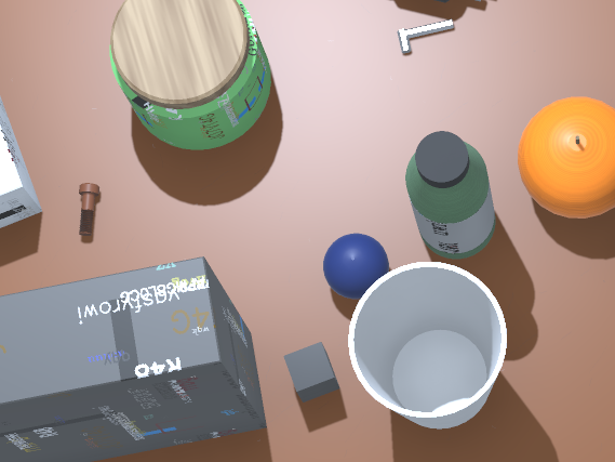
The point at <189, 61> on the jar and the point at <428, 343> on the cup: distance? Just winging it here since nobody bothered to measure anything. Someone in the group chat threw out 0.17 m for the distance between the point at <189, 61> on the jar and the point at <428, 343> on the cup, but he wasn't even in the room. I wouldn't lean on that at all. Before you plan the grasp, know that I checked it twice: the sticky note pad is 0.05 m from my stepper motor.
0.22 m
